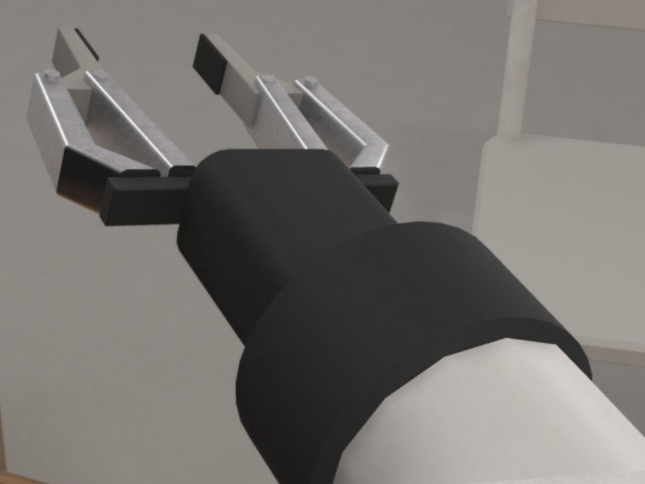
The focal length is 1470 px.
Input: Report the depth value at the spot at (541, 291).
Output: 61 inches.
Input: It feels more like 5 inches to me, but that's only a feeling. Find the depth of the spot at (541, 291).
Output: 61 inches.
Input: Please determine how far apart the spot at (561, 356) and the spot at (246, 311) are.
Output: 3 inches.
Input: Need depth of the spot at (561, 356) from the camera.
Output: 12 inches.
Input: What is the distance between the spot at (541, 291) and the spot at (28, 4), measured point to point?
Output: 75 inches.
